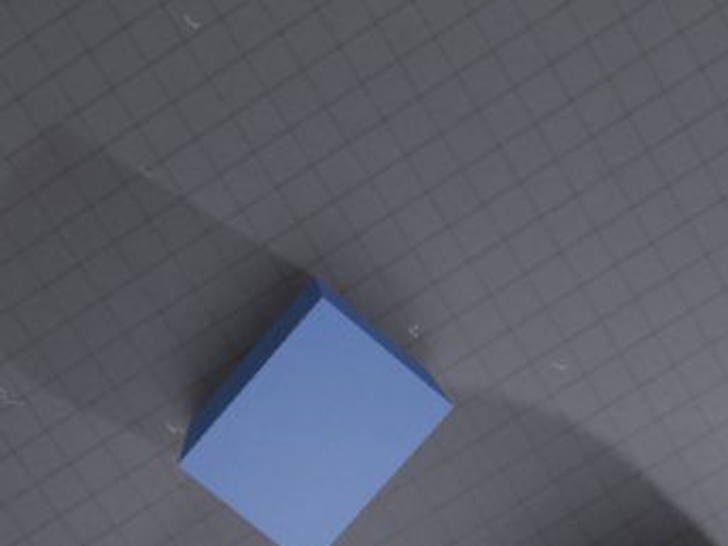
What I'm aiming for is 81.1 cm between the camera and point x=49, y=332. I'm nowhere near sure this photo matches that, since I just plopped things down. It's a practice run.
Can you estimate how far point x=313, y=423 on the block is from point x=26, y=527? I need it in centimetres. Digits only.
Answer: 11.4
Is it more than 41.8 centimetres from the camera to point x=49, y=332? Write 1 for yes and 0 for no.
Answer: 0
